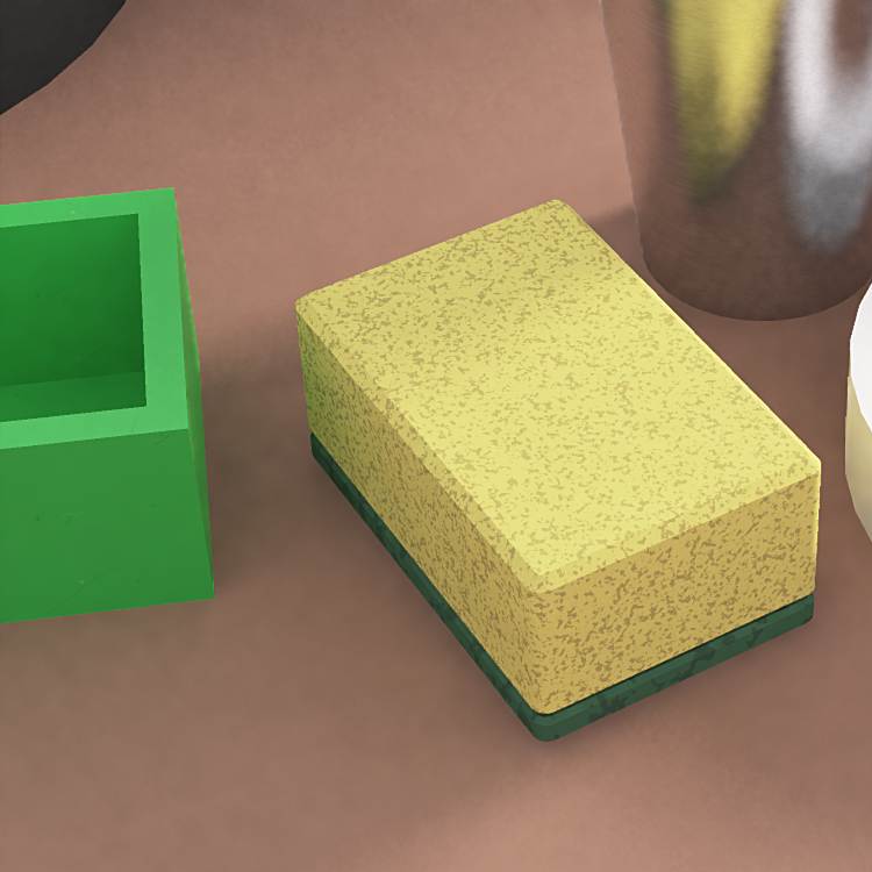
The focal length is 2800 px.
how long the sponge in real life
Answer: About 9.3 centimetres
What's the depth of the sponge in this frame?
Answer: About 46.2 centimetres
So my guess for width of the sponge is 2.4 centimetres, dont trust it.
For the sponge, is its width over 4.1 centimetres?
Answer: Yes
